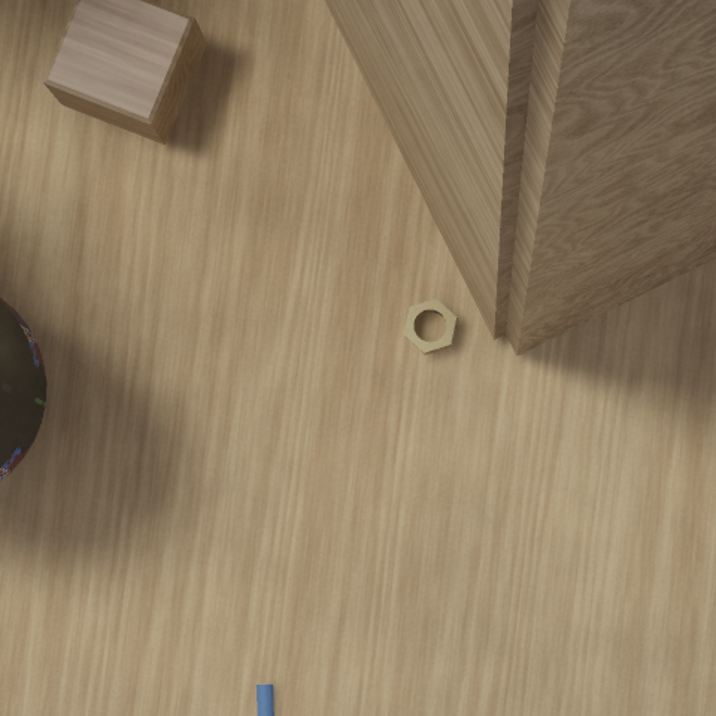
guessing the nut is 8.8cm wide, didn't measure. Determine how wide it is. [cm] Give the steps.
Distance from the camera ≈ 63.2 cm
Endpoints: (404, 335), (455, 319)
Span in the image = √((455 − 404)² + (335 − 319)²) = 53 px
Focal length ≈ 2390 px
Real span = distance from the camera × span in the image ÷ focal length = 63.2 × 53 ÷ 2390 = 1.4 cm
